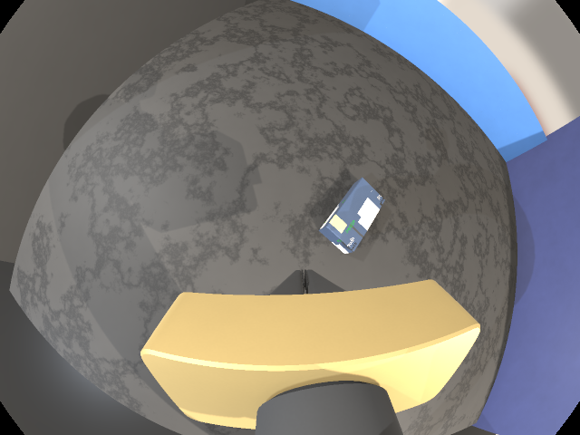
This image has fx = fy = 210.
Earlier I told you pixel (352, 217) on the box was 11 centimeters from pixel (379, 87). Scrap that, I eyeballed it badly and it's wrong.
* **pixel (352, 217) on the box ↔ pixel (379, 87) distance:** 31 centimeters
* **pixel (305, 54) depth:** 32 centimeters
